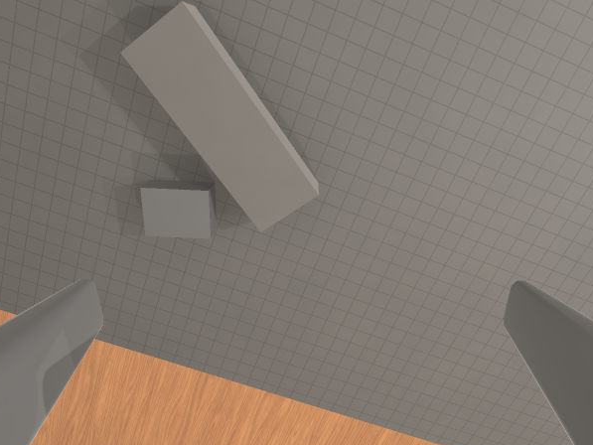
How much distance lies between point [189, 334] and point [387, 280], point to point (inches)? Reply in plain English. The straight-line distance between point [189, 334] and point [387, 280] is 6.5 in.
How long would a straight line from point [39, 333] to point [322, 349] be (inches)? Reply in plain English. The straight-line distance between point [39, 333] and point [322, 349] is 11.8 in.
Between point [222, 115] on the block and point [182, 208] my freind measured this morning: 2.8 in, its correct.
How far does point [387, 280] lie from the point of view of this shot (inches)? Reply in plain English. The distance between the lens and point [387, 280] is 13.1 in.
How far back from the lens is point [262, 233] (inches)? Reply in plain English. The range from the camera to point [262, 233] is 12.8 in.
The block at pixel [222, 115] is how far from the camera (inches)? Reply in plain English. The distance from the camera to the block at pixel [222, 115] is 10.5 in.
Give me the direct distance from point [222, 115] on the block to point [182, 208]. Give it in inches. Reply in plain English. The vector from point [222, 115] on the block to point [182, 208] has a length of 2.8 in.
